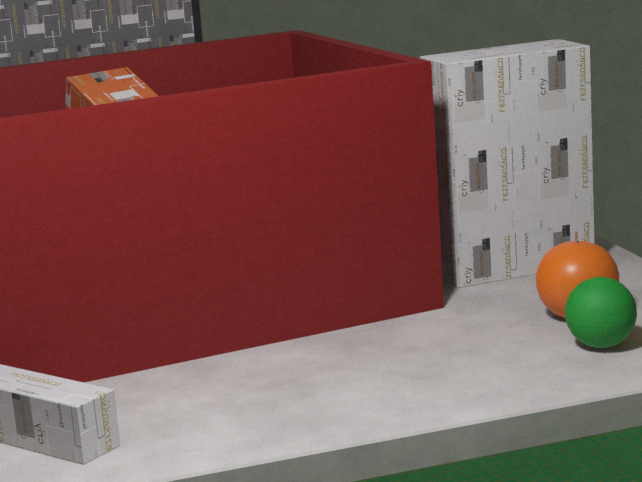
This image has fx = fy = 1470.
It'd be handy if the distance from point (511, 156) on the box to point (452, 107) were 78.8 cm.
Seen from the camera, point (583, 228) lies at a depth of 138.9 cm.
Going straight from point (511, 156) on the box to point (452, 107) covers 7.7 cm.
